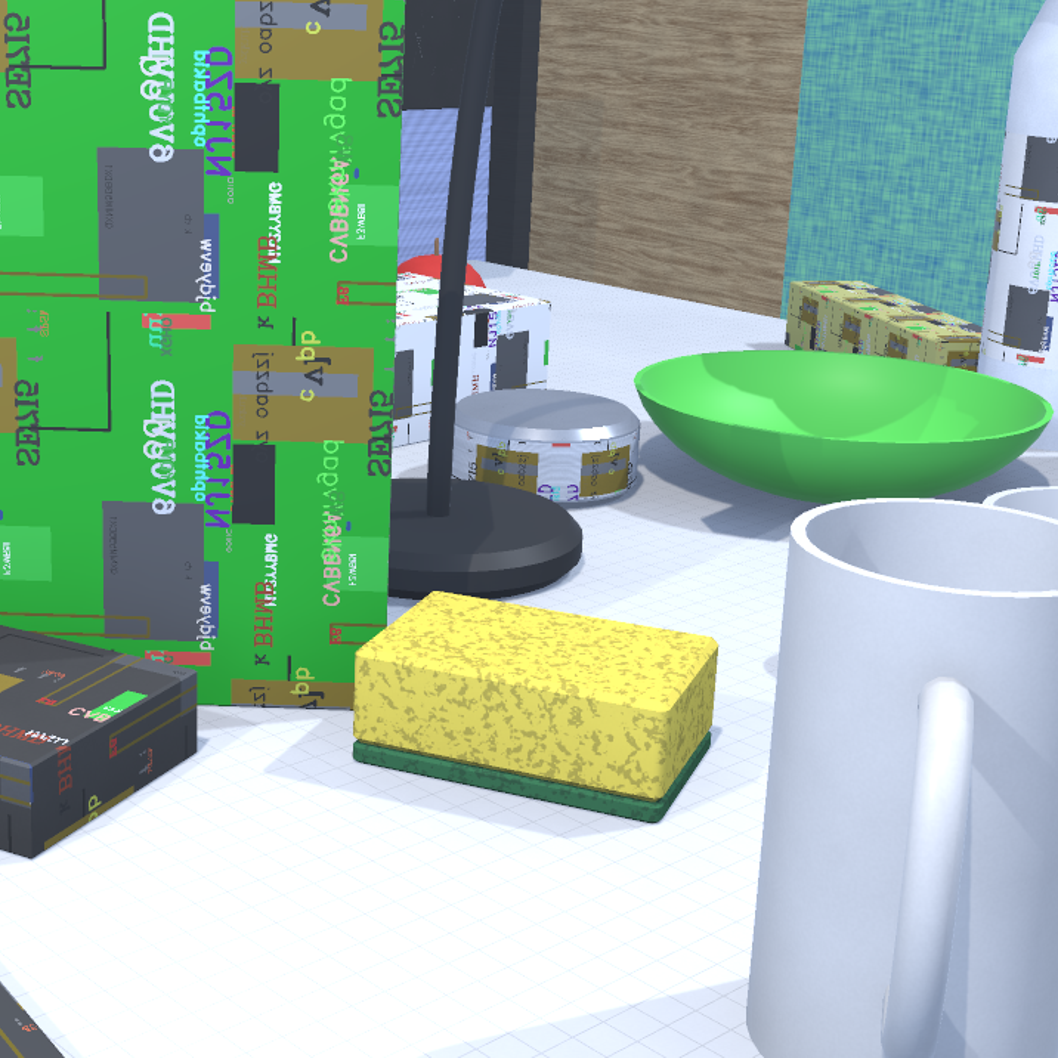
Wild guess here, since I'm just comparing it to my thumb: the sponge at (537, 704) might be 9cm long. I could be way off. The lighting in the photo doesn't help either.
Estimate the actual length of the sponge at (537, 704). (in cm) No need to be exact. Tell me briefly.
Looks like 11cm.

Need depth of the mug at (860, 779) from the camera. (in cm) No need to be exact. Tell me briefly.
37cm, roughly.

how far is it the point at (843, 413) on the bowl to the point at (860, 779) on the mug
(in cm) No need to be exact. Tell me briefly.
Roughly 57cm in a straight line.

